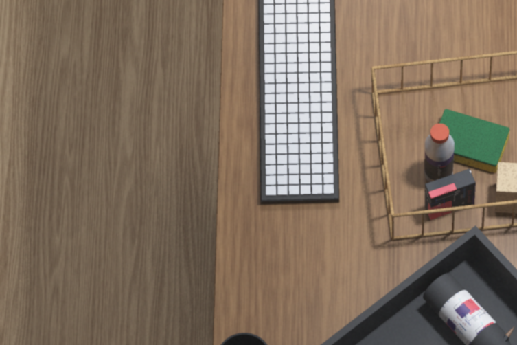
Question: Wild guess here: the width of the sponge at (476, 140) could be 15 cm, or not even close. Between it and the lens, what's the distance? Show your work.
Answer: True span ~ 9.6 cm
Endpoints: (449, 134), (504, 151)
Span in pixels = sqrt((504 - 449)**2 + (151 - 134)**2) = 58 px
Focal length ~ 2950 px
Depth = focal length * true span / span in pixels = 2950 * 9.6 / 58 = 488.3 cm
